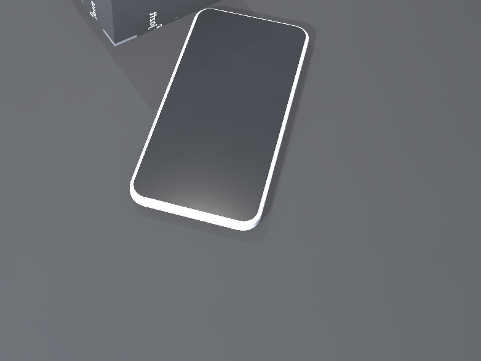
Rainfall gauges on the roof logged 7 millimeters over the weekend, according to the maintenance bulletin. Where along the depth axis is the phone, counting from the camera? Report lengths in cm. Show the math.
True span ≈ 7.6 cm
Opposite edges: (162, 100), (284, 133)
Apparent span = √((284 - 162)² + (133 - 100)²) = 126 px
Focal length ≈ 860 px
Distance = focal length × true span / apparent span = 860 × 7.6 / 126 = 51.9 cm
